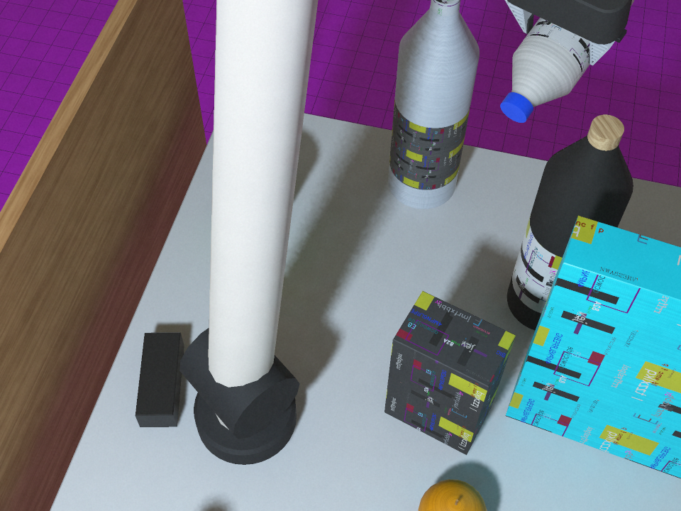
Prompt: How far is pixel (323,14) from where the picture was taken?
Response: About 253.3 cm

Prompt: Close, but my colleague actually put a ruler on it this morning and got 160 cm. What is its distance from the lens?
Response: 160 cm

